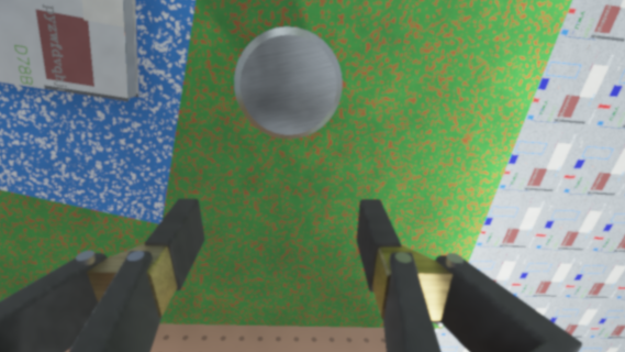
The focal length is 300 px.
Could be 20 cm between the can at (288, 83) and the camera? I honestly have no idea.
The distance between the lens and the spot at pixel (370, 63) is 29.9 cm.
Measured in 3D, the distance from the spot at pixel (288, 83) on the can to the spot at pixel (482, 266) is 178 cm.
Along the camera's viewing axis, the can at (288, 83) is 18.2 cm out.
